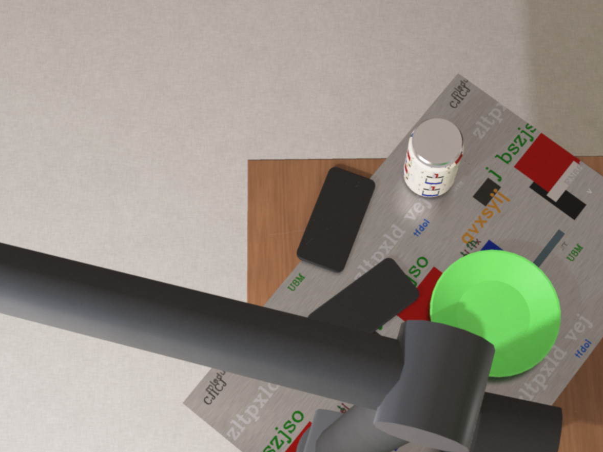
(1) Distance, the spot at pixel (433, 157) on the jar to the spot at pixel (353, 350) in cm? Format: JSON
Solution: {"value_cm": 72}
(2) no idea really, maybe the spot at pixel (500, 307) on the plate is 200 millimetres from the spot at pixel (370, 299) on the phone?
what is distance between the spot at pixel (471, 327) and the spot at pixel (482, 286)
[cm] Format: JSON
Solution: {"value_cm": 6.3}
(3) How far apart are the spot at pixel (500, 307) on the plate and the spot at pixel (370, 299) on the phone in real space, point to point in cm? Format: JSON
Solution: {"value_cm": 18.8}
